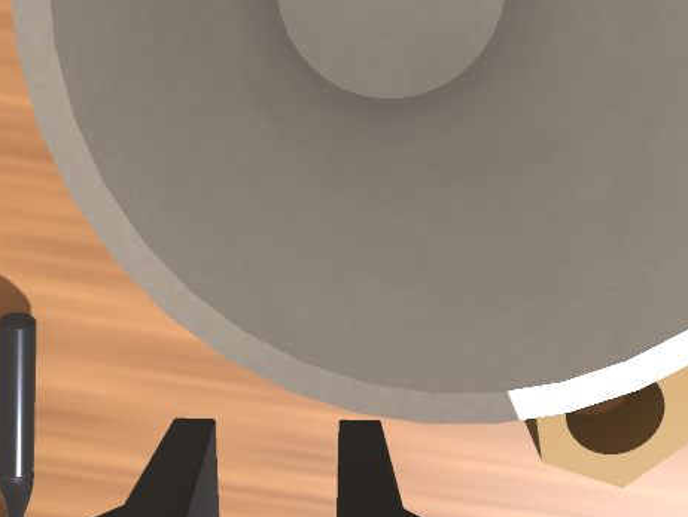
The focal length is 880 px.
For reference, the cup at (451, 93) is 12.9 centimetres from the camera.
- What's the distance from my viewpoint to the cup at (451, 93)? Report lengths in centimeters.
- 12.9 centimetres
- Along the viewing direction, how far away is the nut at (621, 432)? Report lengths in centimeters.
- 14.9 centimetres
